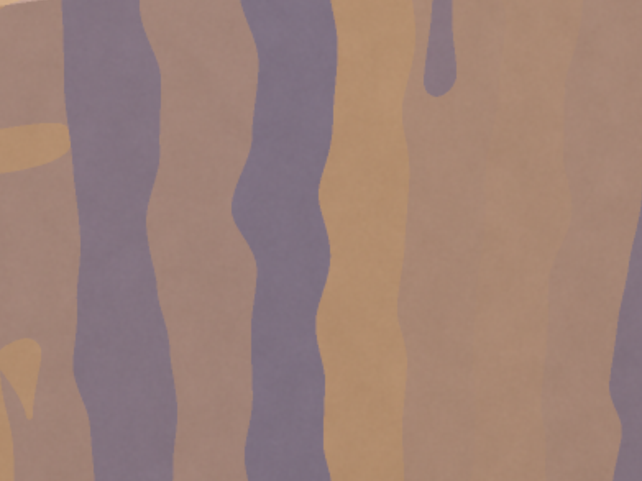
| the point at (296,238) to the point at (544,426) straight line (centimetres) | 17.1 |
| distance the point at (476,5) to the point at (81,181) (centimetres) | 16.1 |
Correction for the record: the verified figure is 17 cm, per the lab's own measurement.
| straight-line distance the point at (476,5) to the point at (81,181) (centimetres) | 17 |
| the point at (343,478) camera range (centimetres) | 113.1 |
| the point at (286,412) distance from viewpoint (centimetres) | 109.5 |
